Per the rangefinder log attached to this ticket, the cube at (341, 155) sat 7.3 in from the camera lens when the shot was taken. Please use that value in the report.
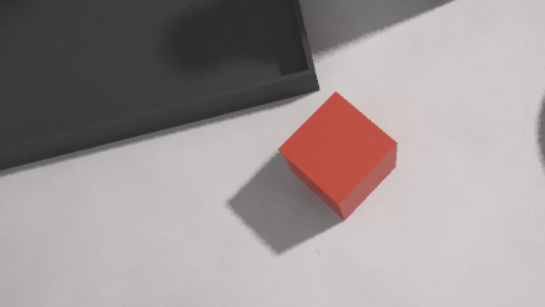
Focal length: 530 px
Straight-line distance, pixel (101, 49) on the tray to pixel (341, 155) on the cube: 5.2 in.
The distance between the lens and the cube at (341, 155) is 7.3 in.
